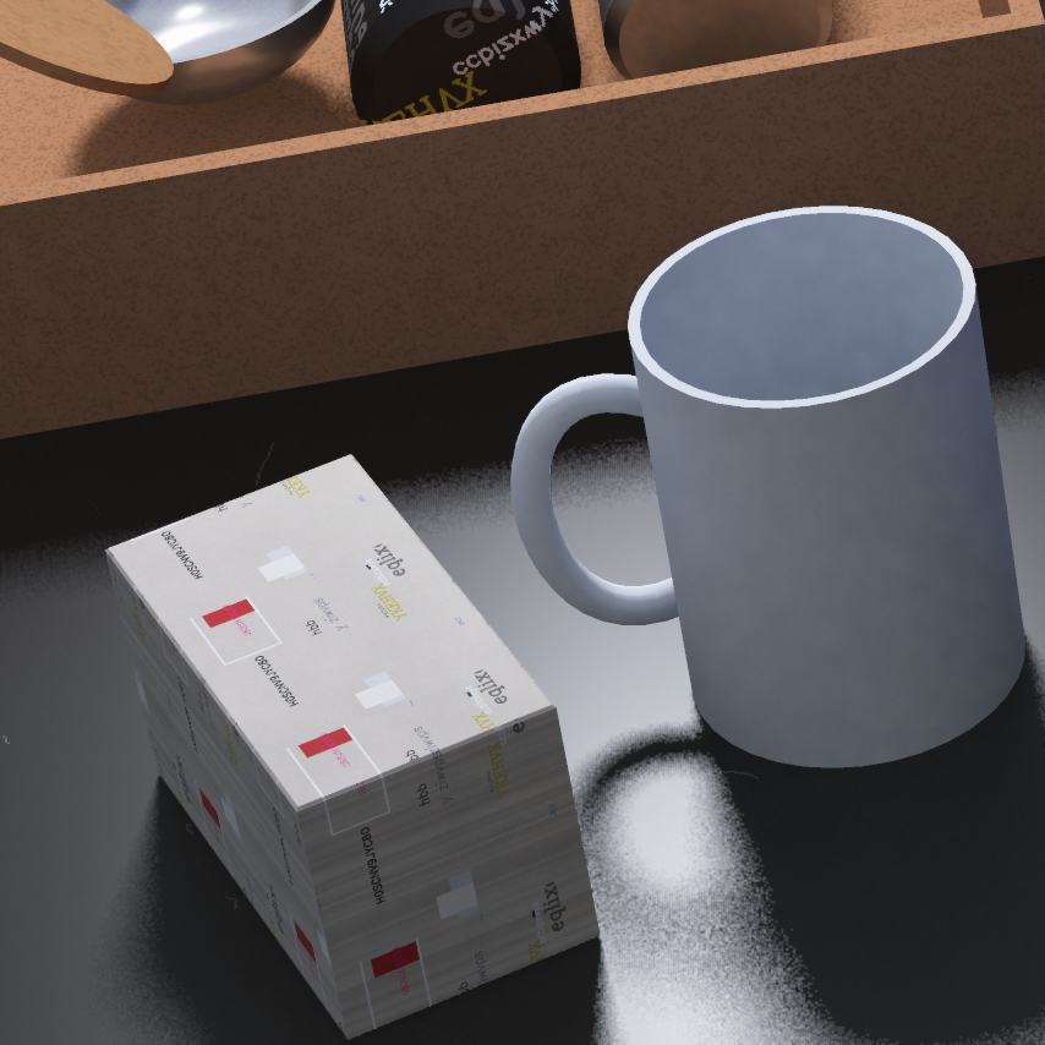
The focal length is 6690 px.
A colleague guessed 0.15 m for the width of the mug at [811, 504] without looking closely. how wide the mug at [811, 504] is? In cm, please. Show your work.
Depth ≈ 168.0 cm
Endpoints: (519, 530), (1000, 463)
Size in the image = √((1000 − 519)² + (530 − 463)²) = 486 px
Physical size = depth × size in the image ÷ focal length = 168.0 × 486 ÷ 6690 = 12.2 cm
